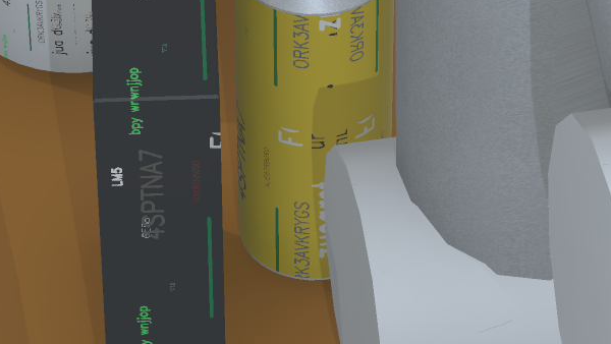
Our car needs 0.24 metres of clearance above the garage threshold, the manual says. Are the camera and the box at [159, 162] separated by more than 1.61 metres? No.
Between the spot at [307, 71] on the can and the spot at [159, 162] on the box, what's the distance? Roughly 0.09 metres in a straight line.
